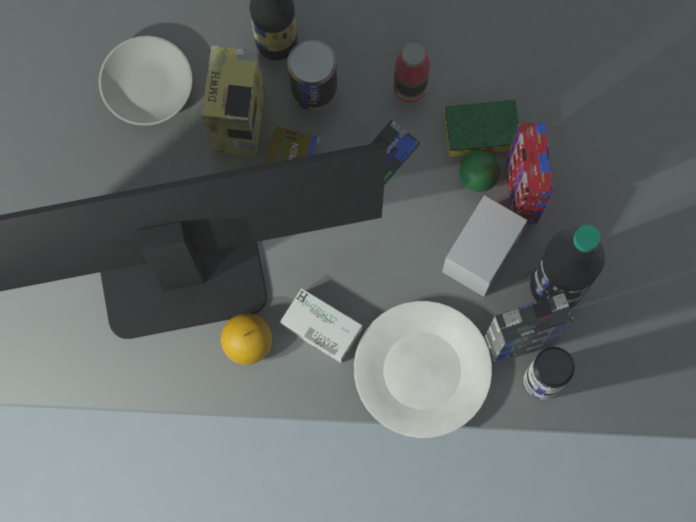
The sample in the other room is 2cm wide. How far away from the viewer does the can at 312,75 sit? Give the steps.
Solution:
Real size ≈ 6.3 cm
Endpoints: (289, 76), (336, 73)
Size in the image = sqrt((336 - 289)^2 + (76 - 73)^2) = 47 px
Focal length ≈ 1660 px
Depth = focal length * real size / size in the image = 1660 * 6.3 / 47 = 222.5 cm
